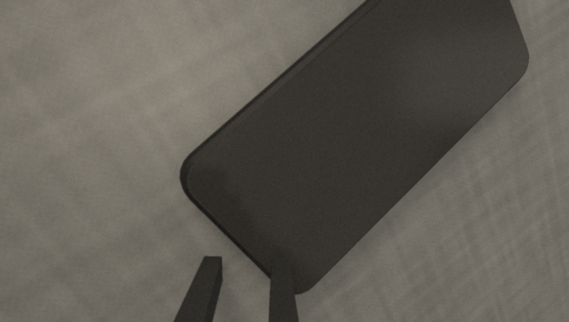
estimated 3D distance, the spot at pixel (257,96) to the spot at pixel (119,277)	0.073 metres
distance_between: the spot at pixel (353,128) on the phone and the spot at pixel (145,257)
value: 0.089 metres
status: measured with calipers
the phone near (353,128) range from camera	0.139 metres
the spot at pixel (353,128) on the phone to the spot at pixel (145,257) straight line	0.089 metres
